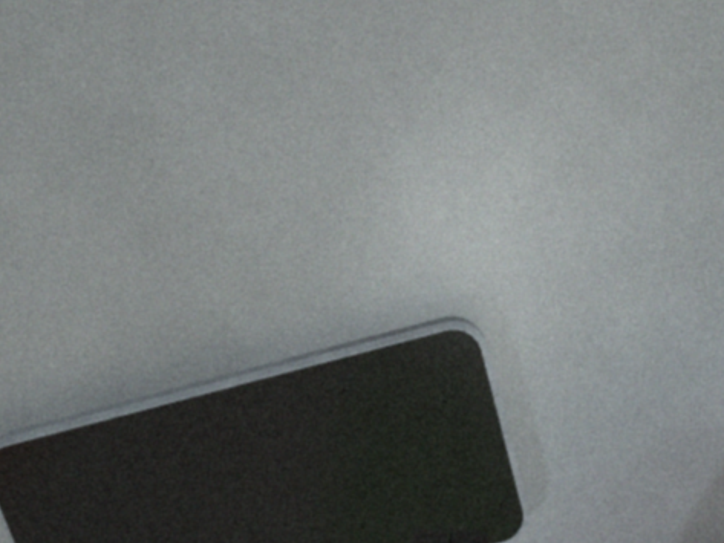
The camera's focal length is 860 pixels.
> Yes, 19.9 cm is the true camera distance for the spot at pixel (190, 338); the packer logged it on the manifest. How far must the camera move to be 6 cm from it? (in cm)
13.9
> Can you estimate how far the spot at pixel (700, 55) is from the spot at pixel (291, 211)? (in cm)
9.6
